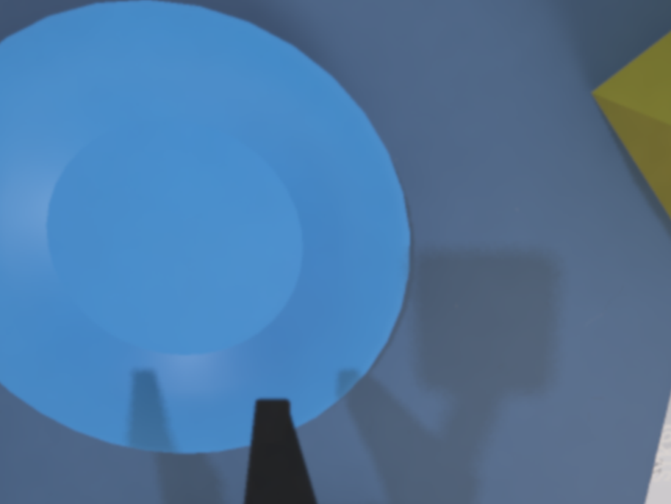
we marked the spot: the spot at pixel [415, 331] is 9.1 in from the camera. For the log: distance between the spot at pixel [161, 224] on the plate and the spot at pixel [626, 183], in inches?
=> approx. 6.1 in
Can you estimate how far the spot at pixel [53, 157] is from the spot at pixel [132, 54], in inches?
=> approx. 1.7 in
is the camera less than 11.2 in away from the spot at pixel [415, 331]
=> yes
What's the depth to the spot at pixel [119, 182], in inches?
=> approx. 7.8 in
